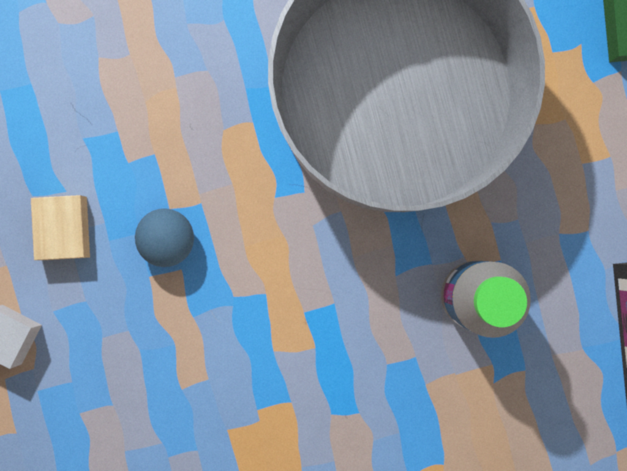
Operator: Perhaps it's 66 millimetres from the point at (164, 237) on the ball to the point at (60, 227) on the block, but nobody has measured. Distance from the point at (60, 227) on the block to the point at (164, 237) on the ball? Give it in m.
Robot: 0.075 meters
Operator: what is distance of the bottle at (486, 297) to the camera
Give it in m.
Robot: 0.665 meters
